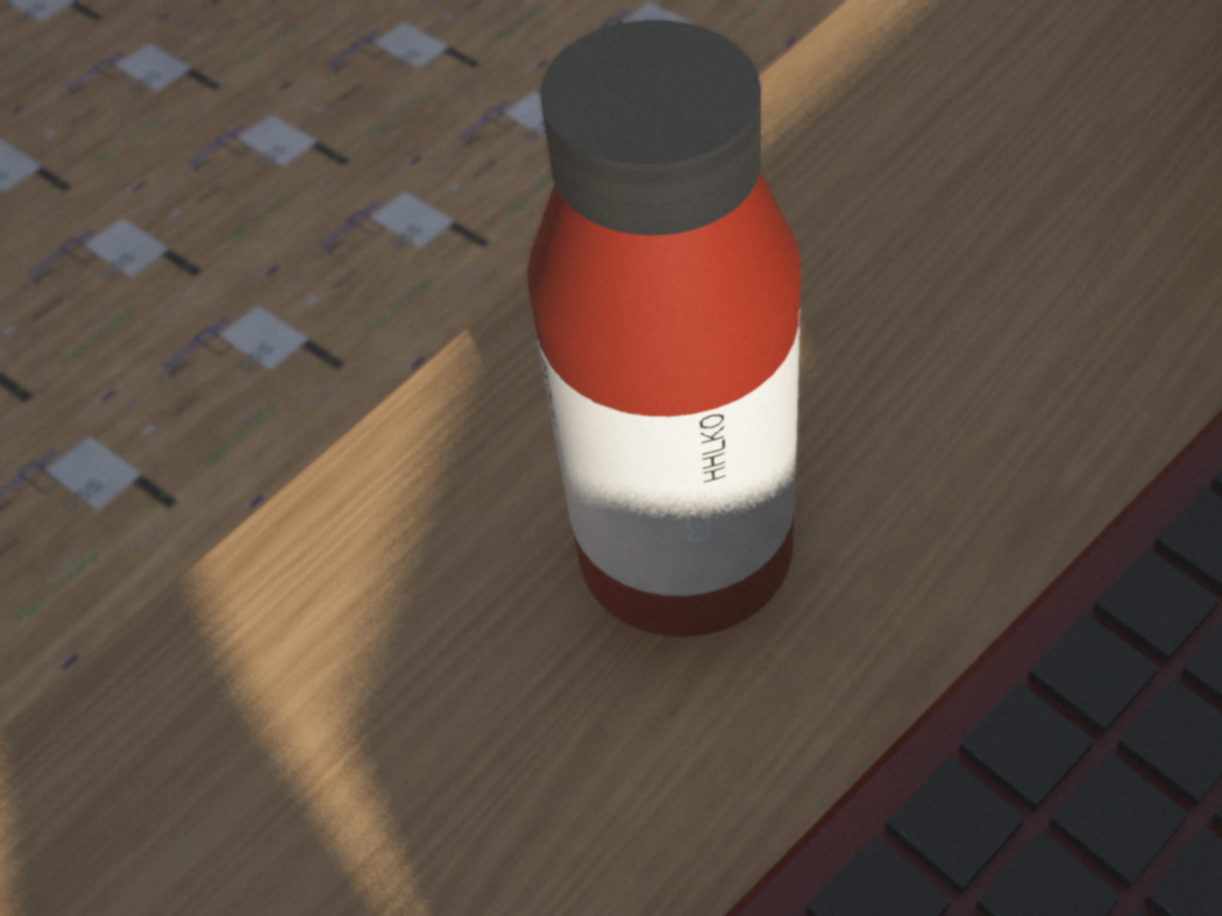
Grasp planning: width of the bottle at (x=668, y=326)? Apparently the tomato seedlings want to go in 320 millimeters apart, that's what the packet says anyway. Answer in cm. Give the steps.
Depth ≈ 22.8 cm
Endpoints: (535, 328), (798, 328)
Apparent span = 798 - 535 = 263 px
Focal length ≈ 1500 px
Real span = depth · apparent span / focal length = 22.8 · 263 / 1500 = 4.0 cm
